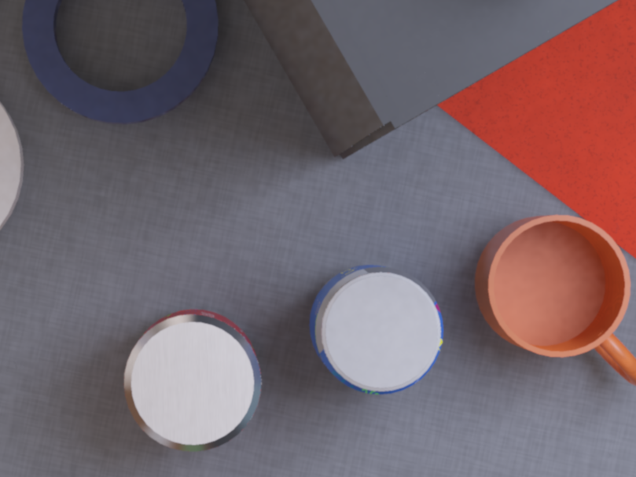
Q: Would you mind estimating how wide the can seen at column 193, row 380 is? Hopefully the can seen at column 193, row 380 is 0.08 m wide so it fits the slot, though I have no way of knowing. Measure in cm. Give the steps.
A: Depth ≈ 149.6 cm
Edges: (143, 430), (242, 331)
Span in pixels = √((242 - 143)² + (430 - 331)²) = 140 px
Focal length ≈ 2780 px
True span = depth · span in pixels / focal length = 149.6 · 140 / 2780 = 7.5 cm
